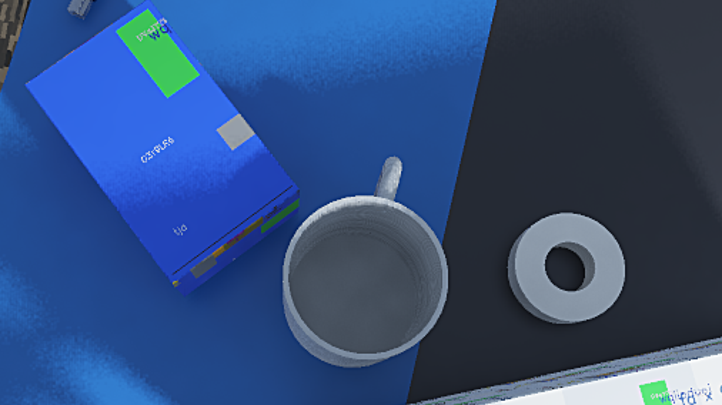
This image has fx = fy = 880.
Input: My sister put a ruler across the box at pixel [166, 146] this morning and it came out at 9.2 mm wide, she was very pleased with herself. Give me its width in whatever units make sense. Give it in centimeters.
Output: Roughly 9.2 centimeters. The 9.2 mm figure must have the wrong number or unit.
